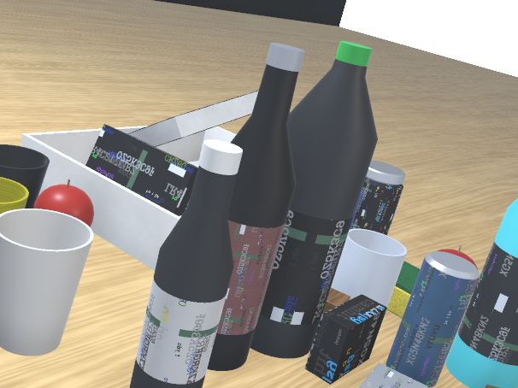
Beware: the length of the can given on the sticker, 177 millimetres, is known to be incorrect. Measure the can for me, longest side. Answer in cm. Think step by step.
Depth ≈ 68.6 cm
Opposite edges: (408, 376), (456, 255)
Apparent span = √((456 − 408)² + (376 − 255)²) = 130 px
Focal length ≈ 690 px
Real span = depth × apparent span / focal length = 68.6 × 130 / 690 = 12.9 cm
